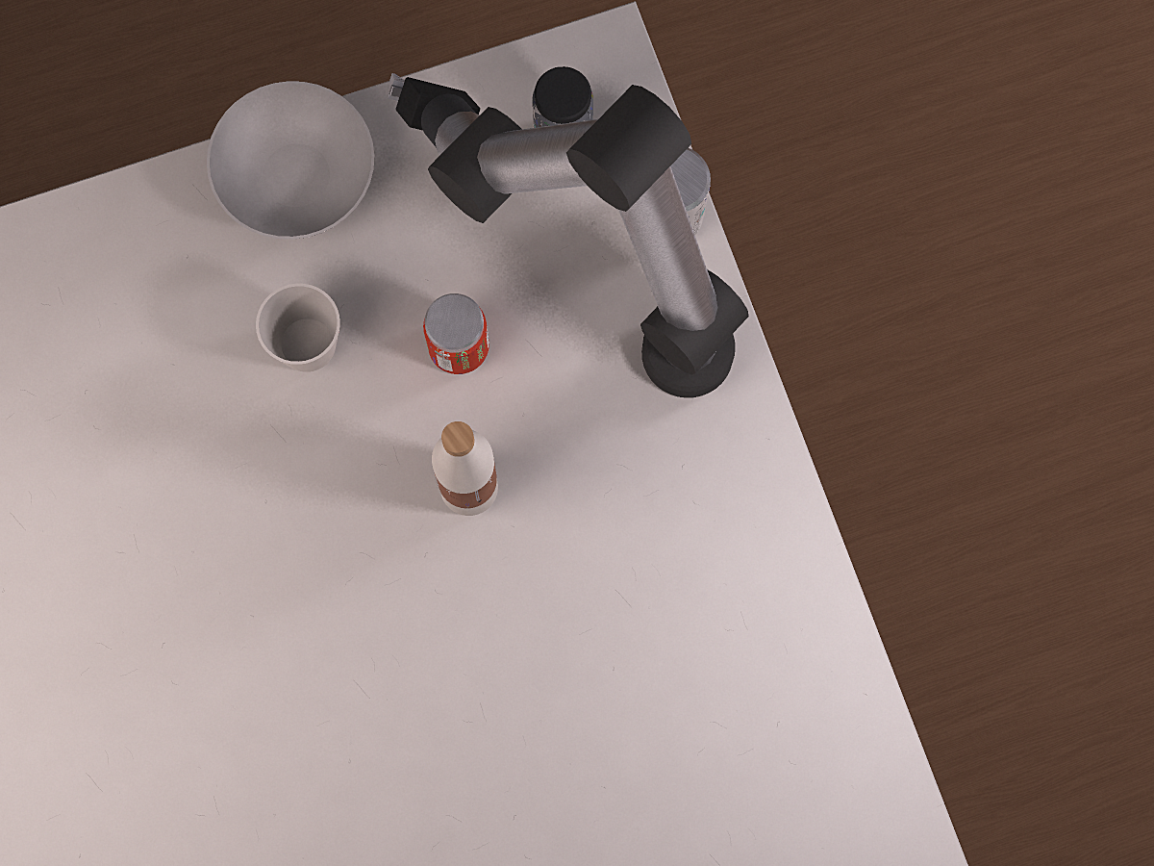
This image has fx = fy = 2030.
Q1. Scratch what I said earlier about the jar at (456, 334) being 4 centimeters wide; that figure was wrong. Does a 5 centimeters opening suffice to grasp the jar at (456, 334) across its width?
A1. no

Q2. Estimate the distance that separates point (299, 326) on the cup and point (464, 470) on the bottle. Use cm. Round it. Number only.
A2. 31

